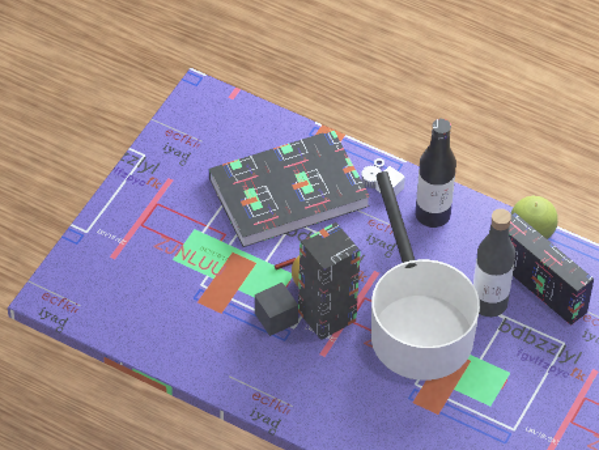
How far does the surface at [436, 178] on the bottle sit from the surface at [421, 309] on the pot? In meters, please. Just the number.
0.21
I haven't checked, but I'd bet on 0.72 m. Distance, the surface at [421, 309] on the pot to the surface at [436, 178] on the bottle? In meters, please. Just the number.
0.21
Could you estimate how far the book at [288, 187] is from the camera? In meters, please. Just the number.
3.97
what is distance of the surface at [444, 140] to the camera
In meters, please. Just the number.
3.8
